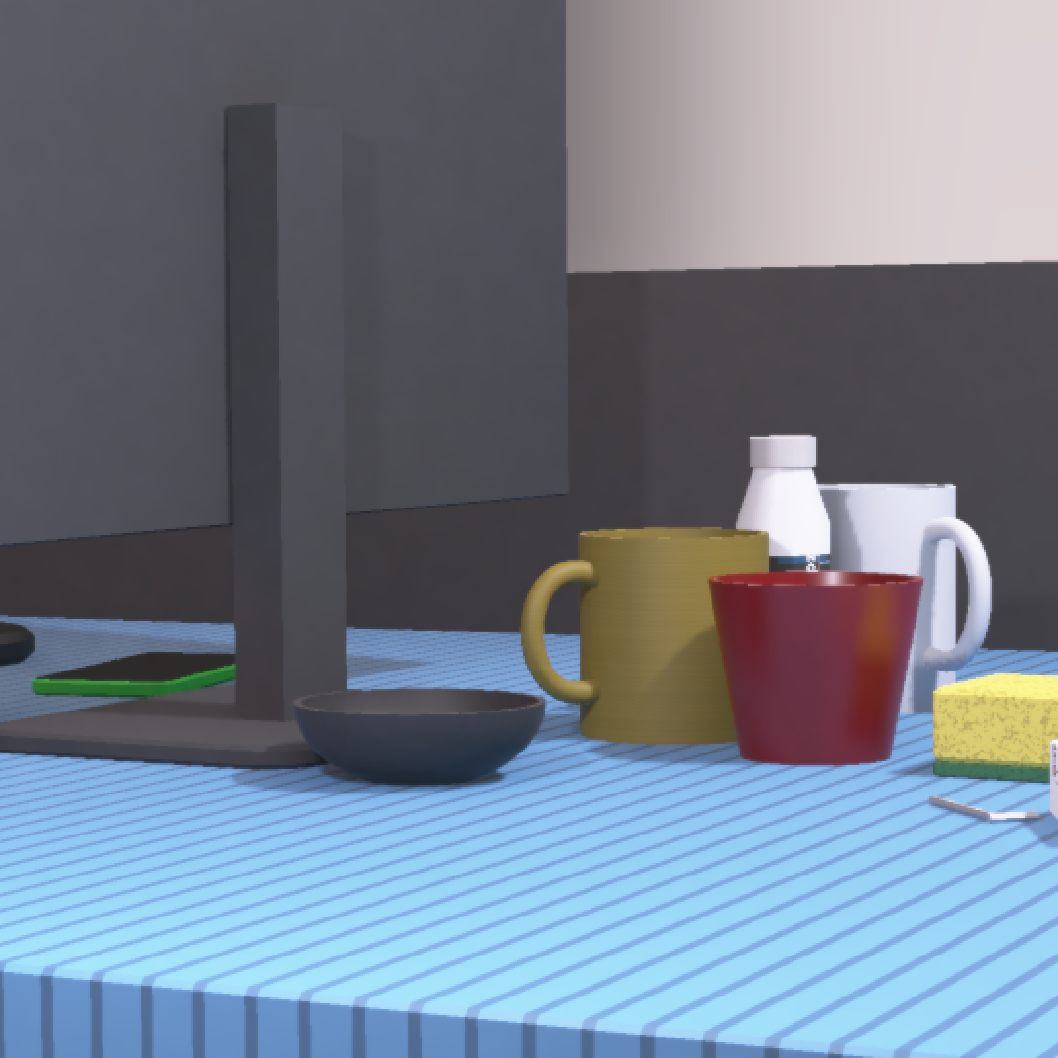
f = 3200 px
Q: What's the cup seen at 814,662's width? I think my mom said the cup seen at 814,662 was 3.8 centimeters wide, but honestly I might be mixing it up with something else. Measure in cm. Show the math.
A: Distance ≈ 131.7 cm
Opposite edges: (725, 668), (906, 668)
Apparent size = 906 − 725 = 181 px
Real size = distance × apparent size ÷ focal length = 131.7 × 181 ÷ 3200 = 7.4 cm
